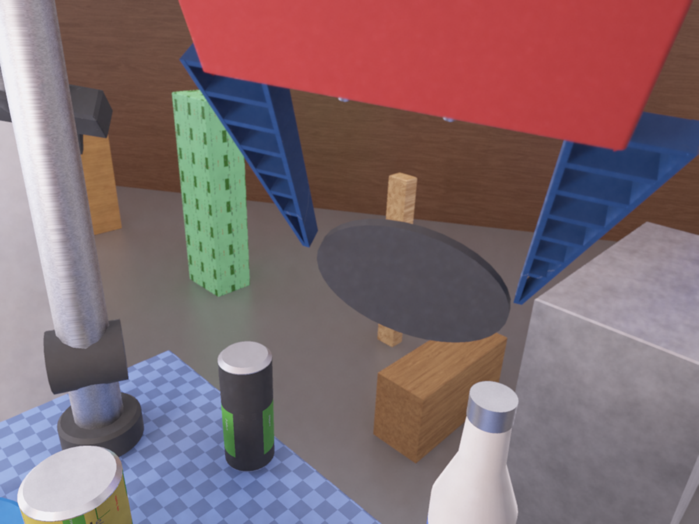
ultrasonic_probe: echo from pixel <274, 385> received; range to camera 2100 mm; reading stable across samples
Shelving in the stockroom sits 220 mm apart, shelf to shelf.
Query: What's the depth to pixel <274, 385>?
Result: 2100 mm
